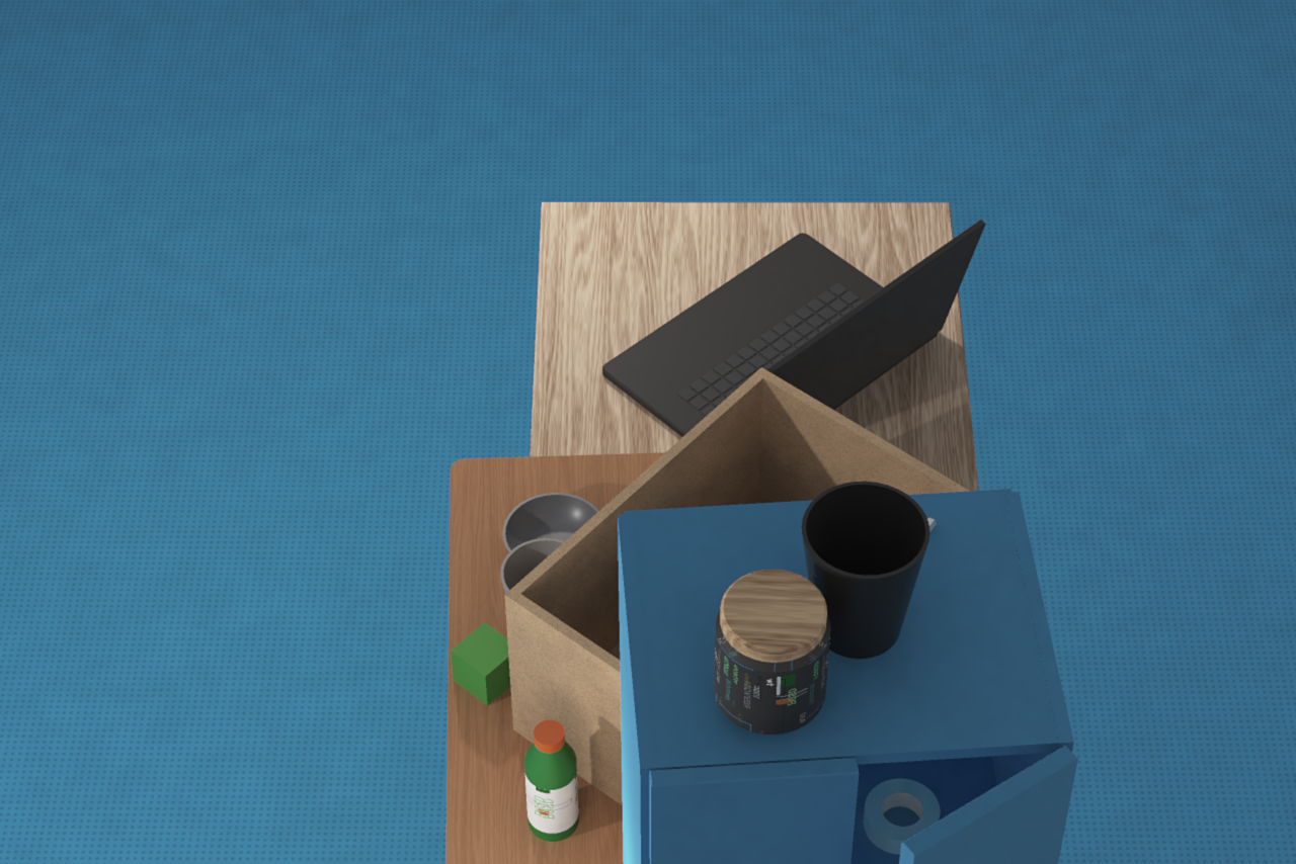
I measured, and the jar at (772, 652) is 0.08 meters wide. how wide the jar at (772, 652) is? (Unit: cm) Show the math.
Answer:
True size = 8.0 cm, as given
Answer: 8.0 cm
